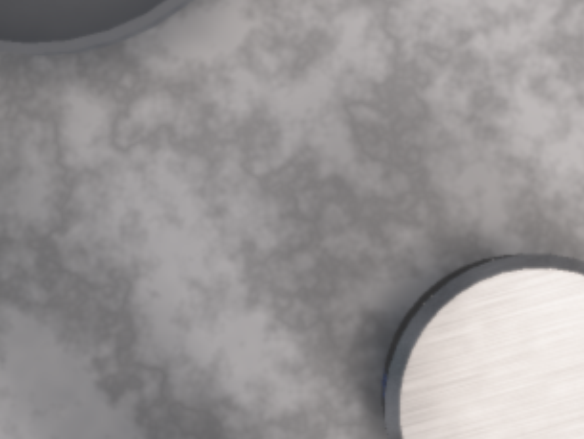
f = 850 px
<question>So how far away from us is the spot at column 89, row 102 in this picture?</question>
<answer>10.9 inches.</answer>
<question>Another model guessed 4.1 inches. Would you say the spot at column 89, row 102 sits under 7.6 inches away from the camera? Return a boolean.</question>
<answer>False</answer>
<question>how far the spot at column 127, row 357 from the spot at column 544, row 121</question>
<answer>6 inches.</answer>
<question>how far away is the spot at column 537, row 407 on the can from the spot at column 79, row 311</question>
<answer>5.7 inches.</answer>
